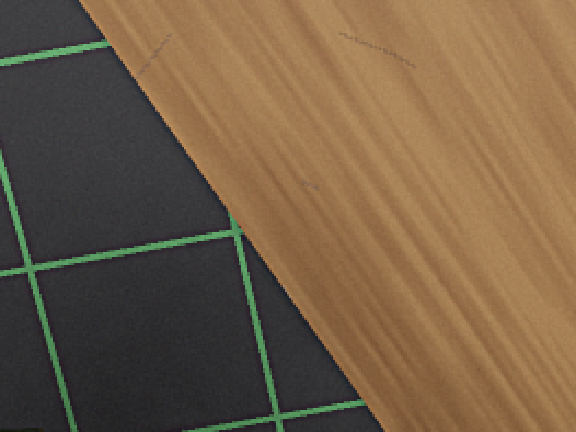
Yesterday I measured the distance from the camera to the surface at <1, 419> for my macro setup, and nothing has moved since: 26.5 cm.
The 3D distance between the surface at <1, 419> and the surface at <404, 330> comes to 8.9 cm.
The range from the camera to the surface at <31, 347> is 25.9 cm.
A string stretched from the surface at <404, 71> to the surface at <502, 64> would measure 2 cm.
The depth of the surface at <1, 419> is 26.5 cm.
